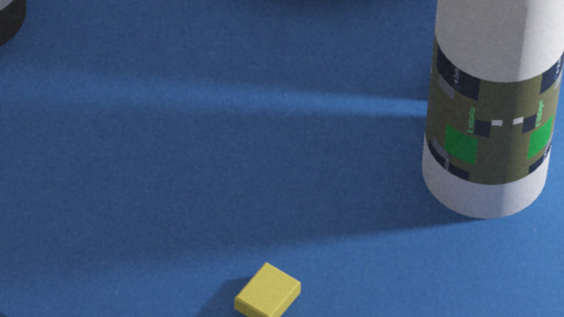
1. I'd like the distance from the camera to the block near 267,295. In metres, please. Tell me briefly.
The block near 267,295 sits about 2.13 m away.
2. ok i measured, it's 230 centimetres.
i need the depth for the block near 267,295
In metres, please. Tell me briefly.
Using the given value, 2.3 m.
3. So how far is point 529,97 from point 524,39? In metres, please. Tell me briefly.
I get 0.07 m.
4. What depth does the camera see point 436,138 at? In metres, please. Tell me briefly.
The depth is 2.32 m.
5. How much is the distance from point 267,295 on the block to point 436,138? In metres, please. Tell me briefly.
I get 0.17 m.
